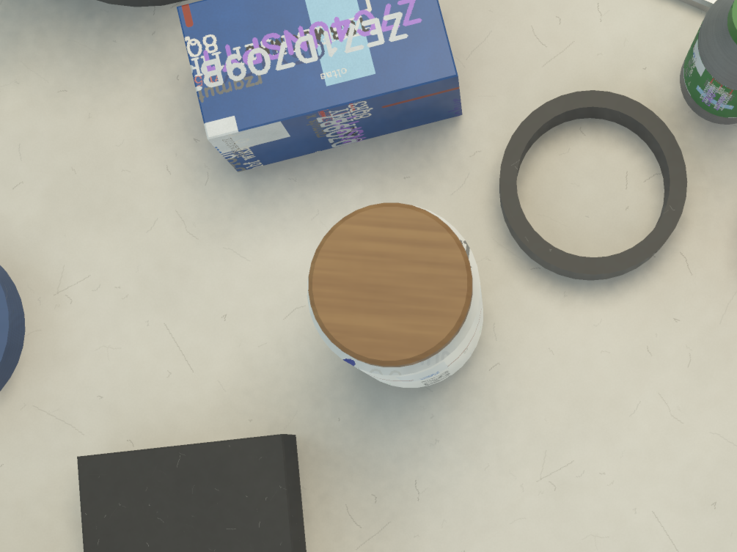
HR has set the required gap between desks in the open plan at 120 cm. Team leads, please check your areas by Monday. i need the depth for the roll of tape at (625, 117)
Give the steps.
Real span ~ 9.2 cm
Endpoints: (499, 185), (686, 185)
Span in pixels = 686 - 499 = 187 px
Focal length ~ 1390 px
Depth = focal length * real span / span in pixels = 1390 * 9.2 / 187 = 68.4 cm
